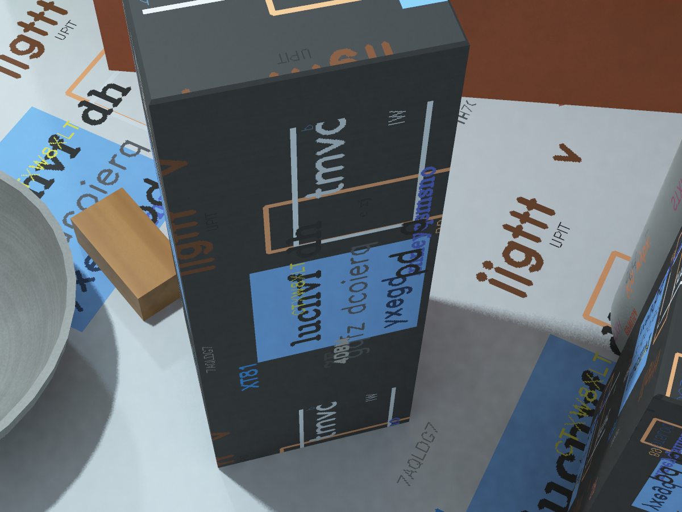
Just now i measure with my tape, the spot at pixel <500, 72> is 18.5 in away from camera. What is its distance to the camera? 18.5 in
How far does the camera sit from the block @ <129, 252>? approx. 16.4 in
